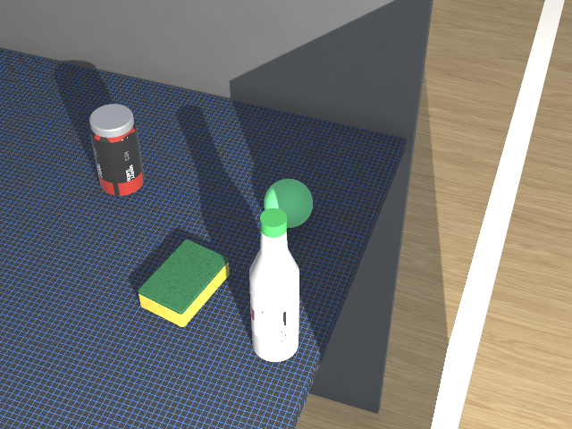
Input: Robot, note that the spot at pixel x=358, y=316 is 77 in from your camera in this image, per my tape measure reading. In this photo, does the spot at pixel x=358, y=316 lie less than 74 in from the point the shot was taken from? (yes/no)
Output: No
